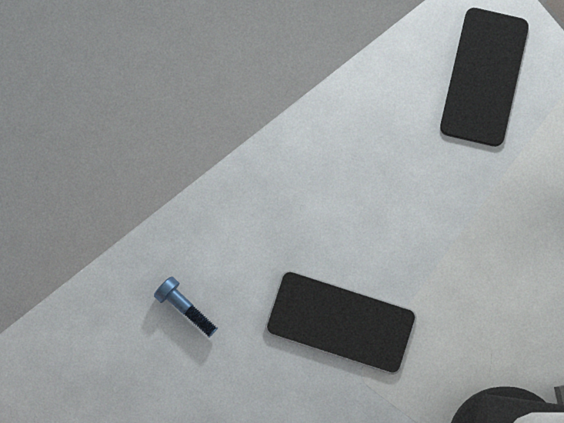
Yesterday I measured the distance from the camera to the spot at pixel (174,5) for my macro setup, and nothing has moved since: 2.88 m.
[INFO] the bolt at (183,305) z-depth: 1.74 m.
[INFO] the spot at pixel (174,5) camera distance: 2.88 m.
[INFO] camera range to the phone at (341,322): 1.76 m.
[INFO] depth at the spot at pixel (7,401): 1.76 m.
